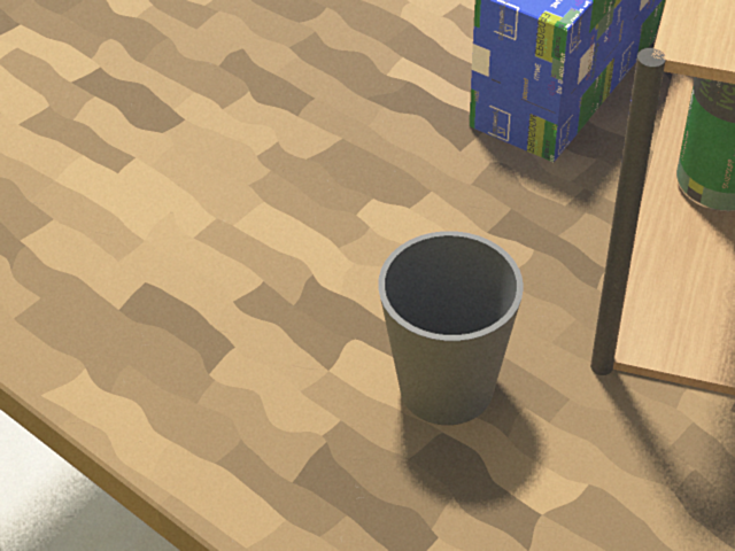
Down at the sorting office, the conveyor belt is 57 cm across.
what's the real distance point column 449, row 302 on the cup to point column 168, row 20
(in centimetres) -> 32.9
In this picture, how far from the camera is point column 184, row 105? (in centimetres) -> 95.6
